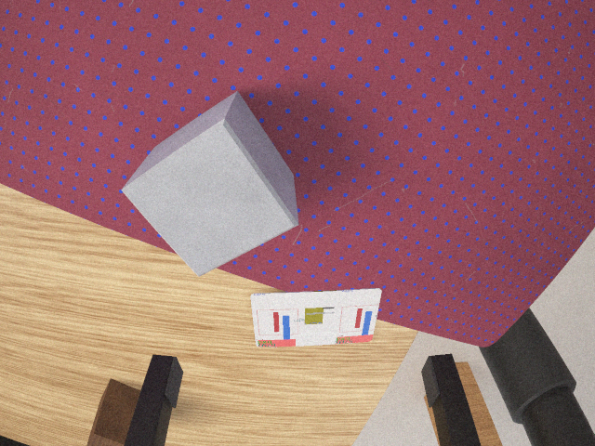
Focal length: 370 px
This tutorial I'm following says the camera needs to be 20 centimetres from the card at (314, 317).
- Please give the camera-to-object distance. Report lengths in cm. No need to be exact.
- 25 centimetres.
